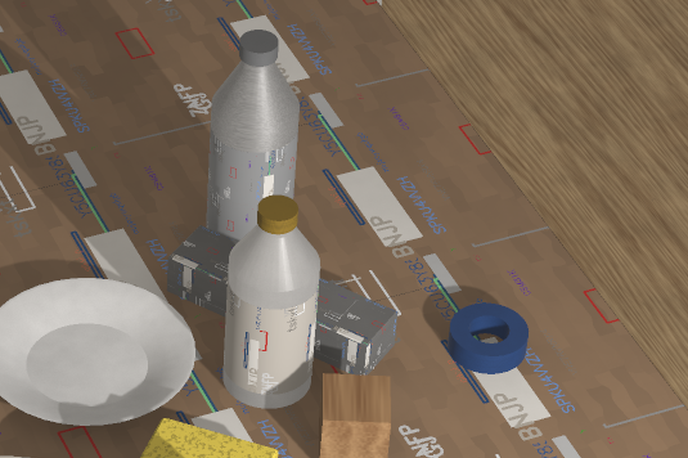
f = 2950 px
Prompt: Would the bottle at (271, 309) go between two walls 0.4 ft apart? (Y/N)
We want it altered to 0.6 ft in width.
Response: Y

